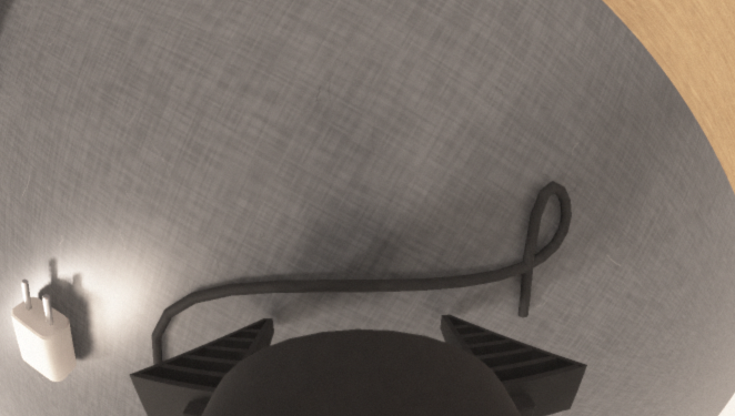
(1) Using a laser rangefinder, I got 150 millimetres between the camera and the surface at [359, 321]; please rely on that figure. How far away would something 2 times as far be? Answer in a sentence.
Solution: That would be 300 millimetres.
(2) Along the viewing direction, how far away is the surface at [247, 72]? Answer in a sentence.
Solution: The surface at [247, 72] sits 121 millimetres from the camera.
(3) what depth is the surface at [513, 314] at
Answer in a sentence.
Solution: The surface at [513, 314] sits 156 millimetres from the camera.
